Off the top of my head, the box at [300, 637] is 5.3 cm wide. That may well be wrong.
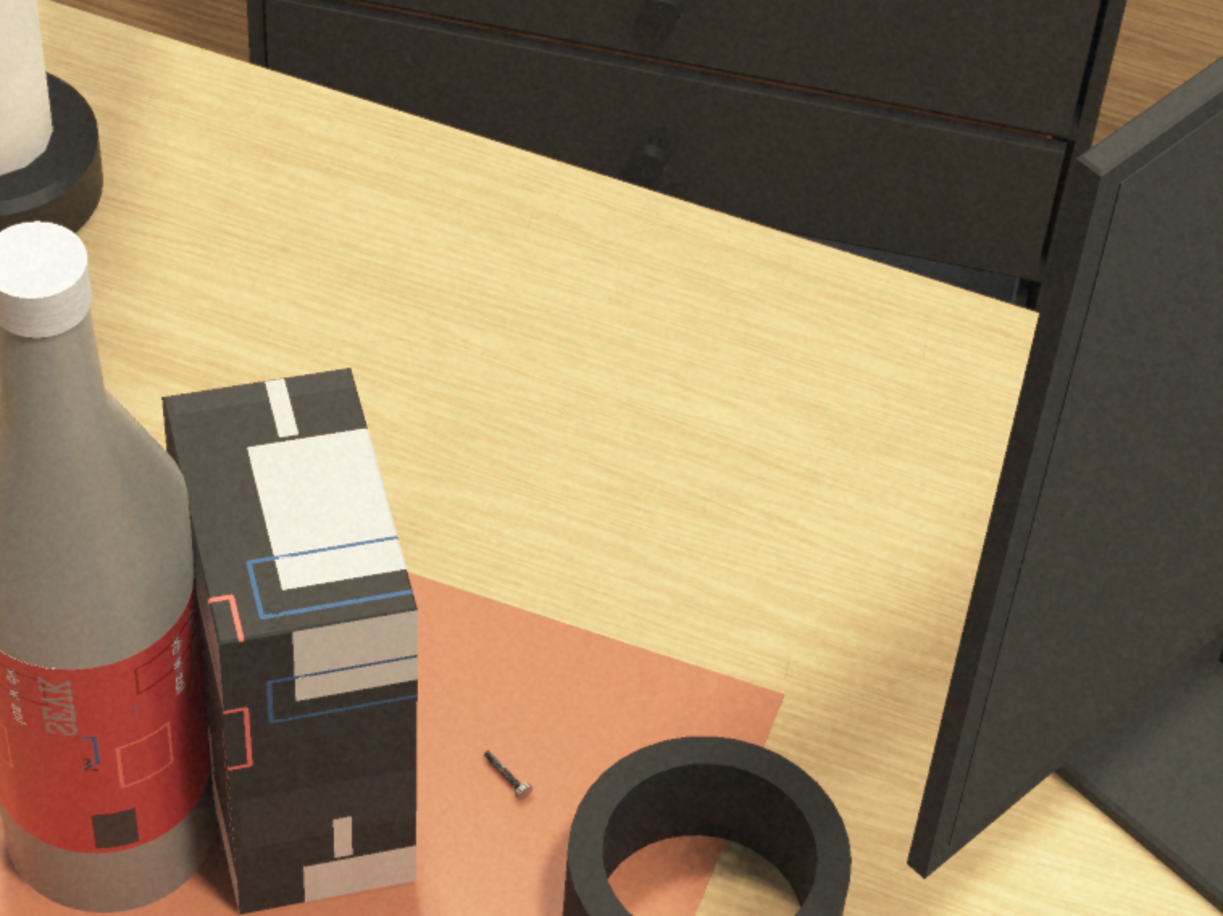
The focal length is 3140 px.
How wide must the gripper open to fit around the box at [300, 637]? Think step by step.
Distance from the camera ≈ 101.7 cm
Edge pixels: (202, 653), (416, 624)
Span in the image = √((416 - 202)² + (653 - 624)²) = 216 px
Real span = distance from the camera · span in the image / focal length = 101.7 · 216 / 3140 = 7.0 cm
